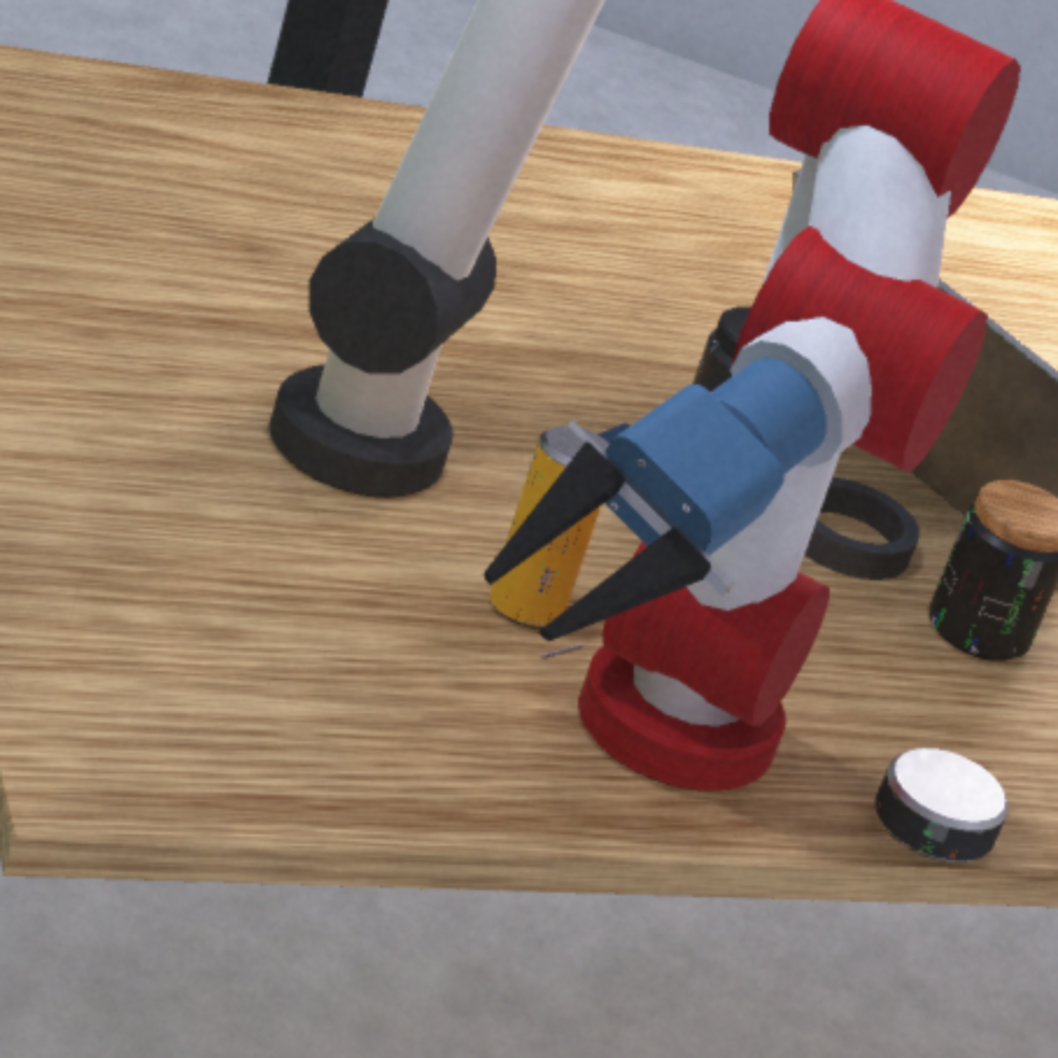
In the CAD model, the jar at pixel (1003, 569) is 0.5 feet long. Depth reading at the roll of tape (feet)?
9.6 feet
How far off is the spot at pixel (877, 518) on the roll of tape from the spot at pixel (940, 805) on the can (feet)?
1.6 feet
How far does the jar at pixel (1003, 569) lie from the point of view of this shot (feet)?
9 feet
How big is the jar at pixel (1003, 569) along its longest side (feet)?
0.5 feet
